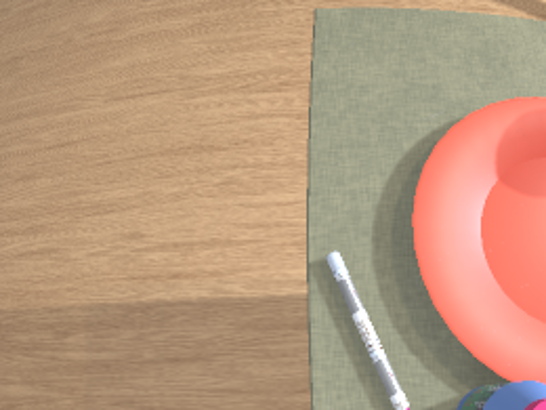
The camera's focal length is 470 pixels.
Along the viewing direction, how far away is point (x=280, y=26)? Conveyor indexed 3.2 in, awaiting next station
Roughly 56 in
